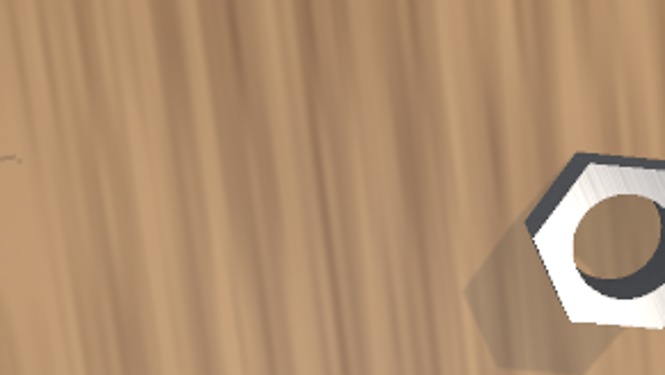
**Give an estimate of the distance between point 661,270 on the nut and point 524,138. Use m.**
Looks like 0.023 meters.

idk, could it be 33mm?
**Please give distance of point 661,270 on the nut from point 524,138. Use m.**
roughly 0.023 meters

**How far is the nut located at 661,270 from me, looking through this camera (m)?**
I'd estimate 0.153 meters.

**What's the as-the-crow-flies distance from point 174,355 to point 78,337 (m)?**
That's roughly 0.013 meters.

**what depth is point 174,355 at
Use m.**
Estimated at 0.164 meters.

